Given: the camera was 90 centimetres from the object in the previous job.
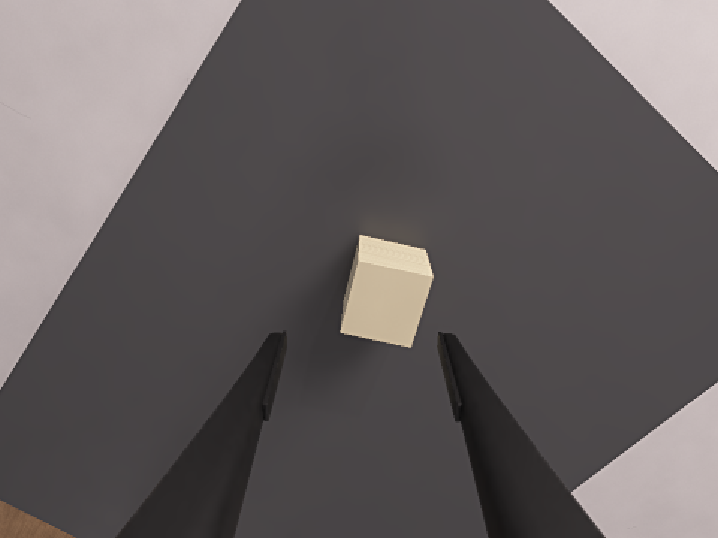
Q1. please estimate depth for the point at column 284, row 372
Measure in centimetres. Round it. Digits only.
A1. 32

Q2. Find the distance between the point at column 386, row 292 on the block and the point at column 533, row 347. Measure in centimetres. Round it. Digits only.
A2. 11

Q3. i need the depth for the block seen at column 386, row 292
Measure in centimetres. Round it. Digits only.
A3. 25

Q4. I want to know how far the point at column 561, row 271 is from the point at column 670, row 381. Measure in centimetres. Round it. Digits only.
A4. 11

